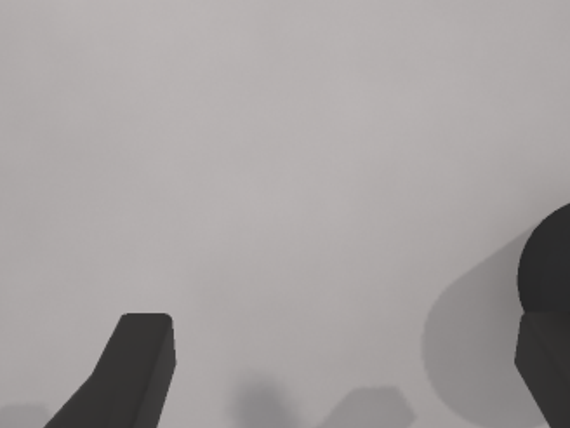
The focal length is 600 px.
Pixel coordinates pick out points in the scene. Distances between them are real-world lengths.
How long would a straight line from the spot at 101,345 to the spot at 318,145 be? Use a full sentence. Measured in 3D, the distance from the spot at 101,345 to the spot at 318,145 is 2.9 inches.
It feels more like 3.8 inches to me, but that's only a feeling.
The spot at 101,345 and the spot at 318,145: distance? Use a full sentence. The vector from the spot at 101,345 to the spot at 318,145 has a length of 2.9 inches.
